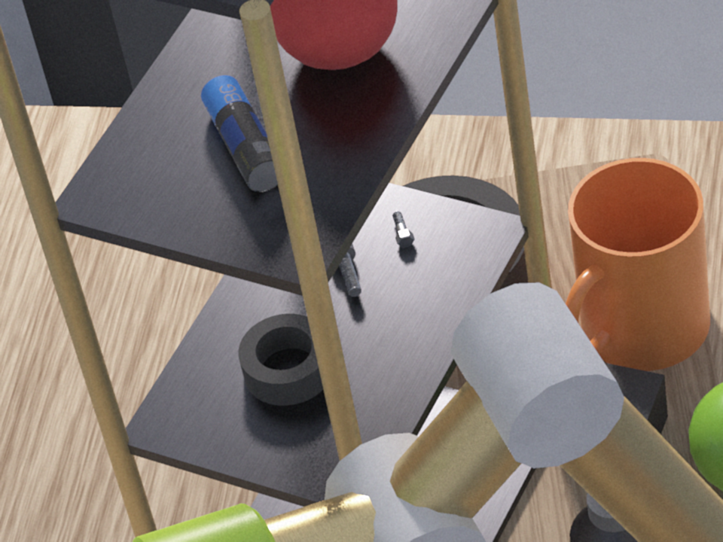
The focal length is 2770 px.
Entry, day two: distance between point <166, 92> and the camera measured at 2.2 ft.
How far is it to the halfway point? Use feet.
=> 1.1 ft
